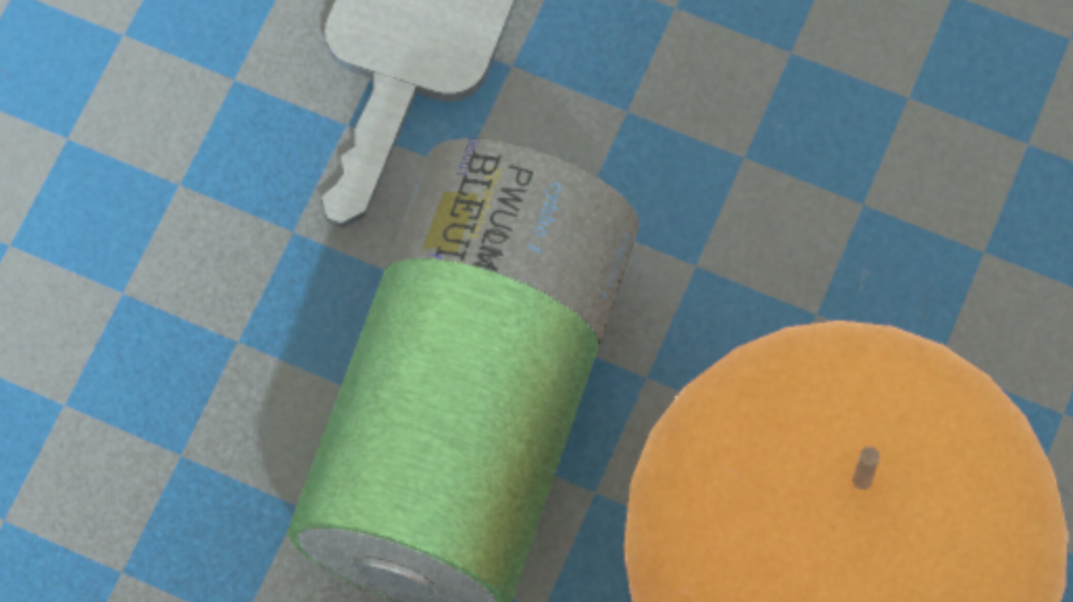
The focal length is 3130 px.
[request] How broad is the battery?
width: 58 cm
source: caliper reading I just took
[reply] It looks closer to 3.2 cm, so I'd double-check that 58 cm.
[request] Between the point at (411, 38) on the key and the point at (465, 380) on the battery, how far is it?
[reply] Approximately 7.3 cm
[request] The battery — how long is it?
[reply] Approximately 6.6 cm
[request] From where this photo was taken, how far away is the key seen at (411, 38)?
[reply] Approximately 48.8 cm
